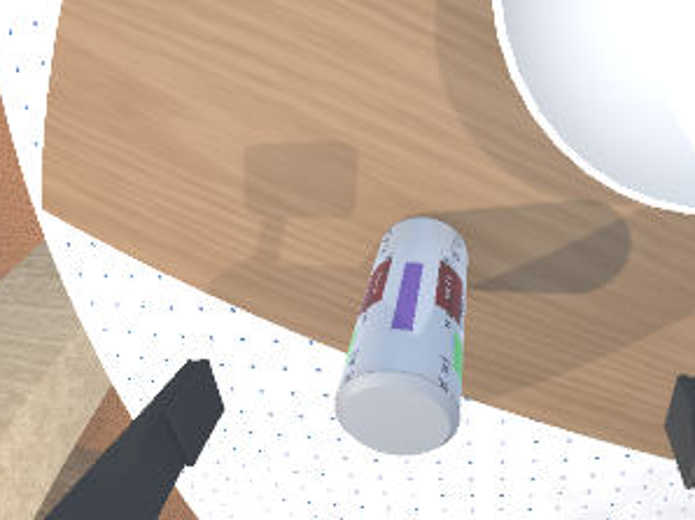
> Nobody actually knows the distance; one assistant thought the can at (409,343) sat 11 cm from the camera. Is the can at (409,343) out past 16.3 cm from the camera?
Yes
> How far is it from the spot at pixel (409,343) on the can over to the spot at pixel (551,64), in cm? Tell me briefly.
Approximately 13.6 cm.
